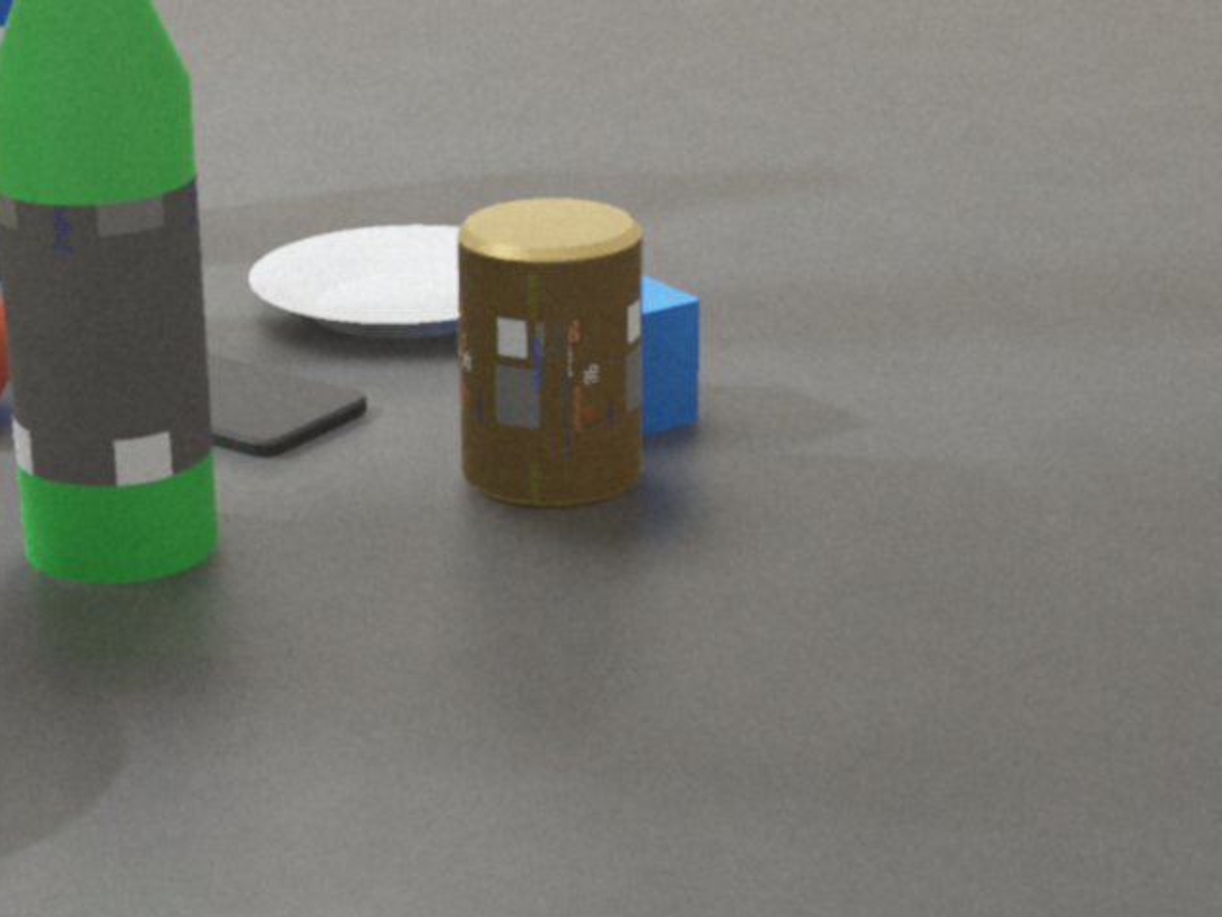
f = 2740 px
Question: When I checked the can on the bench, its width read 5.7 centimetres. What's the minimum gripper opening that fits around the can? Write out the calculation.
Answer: Real size = 5.7 cm (as stated)
There's nothing to calculate: the width is 5.7 cm.
